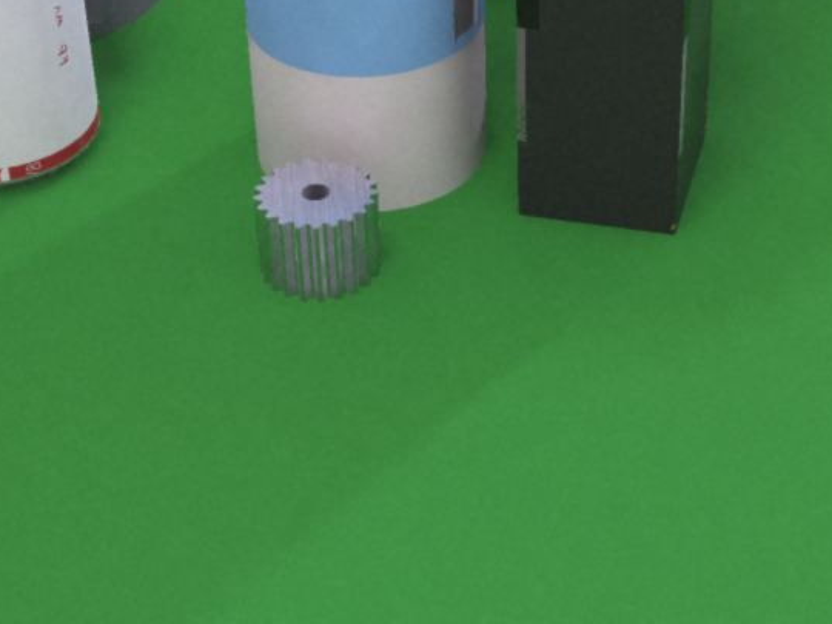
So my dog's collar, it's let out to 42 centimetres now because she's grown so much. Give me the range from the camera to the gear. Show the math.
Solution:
Physical size ≈ 2.9 cm
Edges: (258, 234), (378, 225)
Size in the image = √((378 - 258)² + (234 - 225)²) = 120 px
Focal length ≈ 2330 px
Depth = focal length · physical size / size in the image = 2330 · 2.9 / 120 = 56.3 cm
